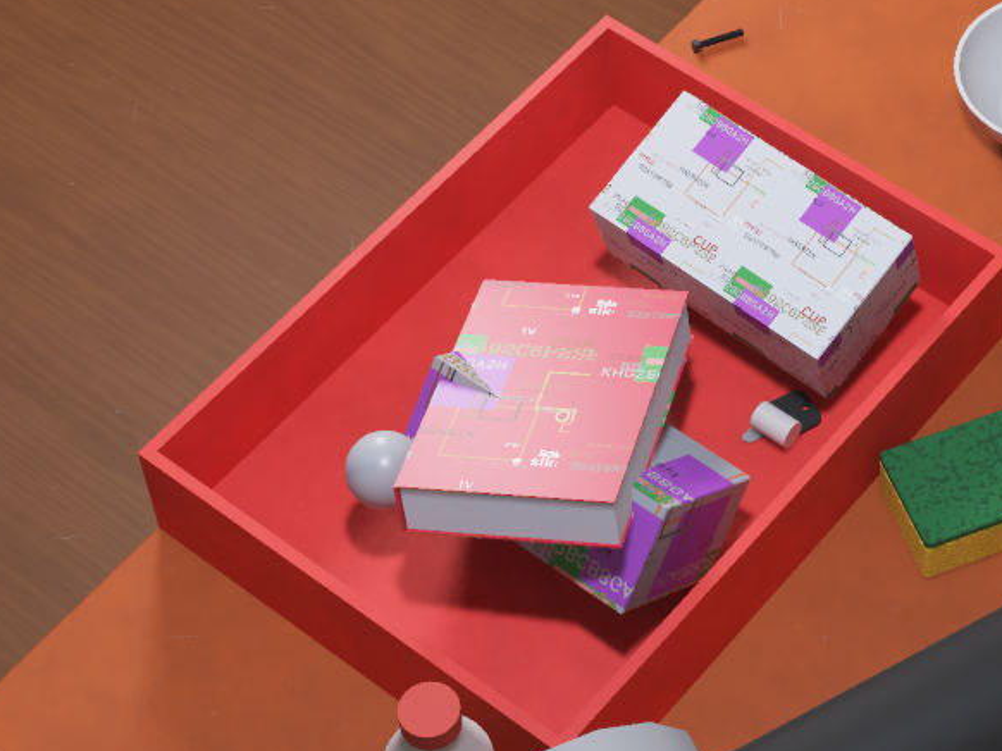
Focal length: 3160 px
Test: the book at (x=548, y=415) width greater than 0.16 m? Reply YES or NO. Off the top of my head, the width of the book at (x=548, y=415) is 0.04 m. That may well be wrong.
NO

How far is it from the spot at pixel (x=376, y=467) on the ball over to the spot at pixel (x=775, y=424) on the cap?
In the real scene, the spot at pixel (x=376, y=467) on the ball and the spot at pixel (x=775, y=424) on the cap are separated by 0.24 m, point to point.

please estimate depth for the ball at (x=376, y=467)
Along the camera's viewing axis, the ball at (x=376, y=467) is 1.69 m out.

